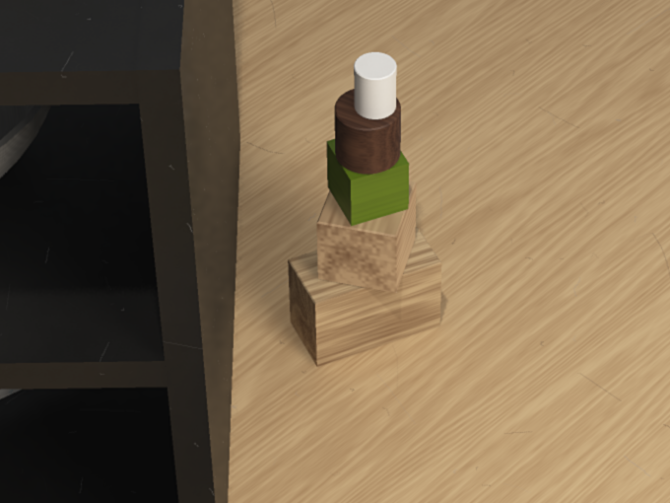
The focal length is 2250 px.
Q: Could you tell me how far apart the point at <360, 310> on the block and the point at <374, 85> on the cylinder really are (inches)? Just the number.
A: 5
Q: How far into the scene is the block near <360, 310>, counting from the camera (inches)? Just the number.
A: 41
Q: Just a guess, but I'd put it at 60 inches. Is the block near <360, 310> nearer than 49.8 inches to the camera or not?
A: yes
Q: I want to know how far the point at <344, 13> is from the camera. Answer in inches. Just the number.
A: 48.9
